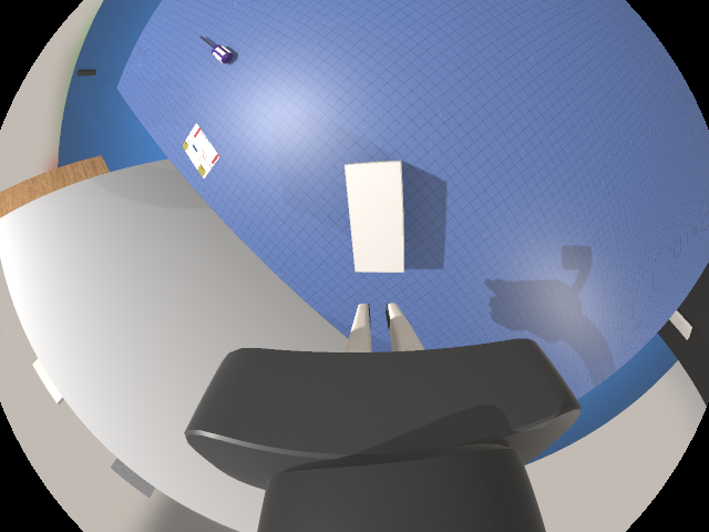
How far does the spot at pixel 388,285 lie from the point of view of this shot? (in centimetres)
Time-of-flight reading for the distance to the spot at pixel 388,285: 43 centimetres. 43
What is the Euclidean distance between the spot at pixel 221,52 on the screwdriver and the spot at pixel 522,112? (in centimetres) 52.8
